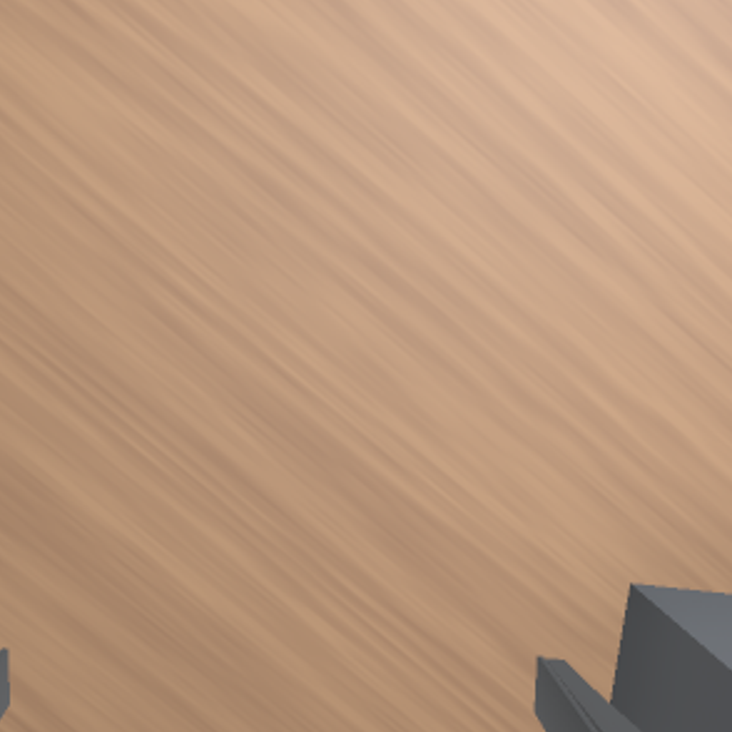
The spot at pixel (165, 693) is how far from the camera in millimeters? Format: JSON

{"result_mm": 260}

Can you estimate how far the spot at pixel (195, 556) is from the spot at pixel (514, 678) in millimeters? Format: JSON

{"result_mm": 102}

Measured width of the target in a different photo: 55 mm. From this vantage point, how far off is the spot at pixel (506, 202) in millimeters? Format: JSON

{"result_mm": 256}

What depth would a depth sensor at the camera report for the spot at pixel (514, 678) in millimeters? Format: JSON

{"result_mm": 269}

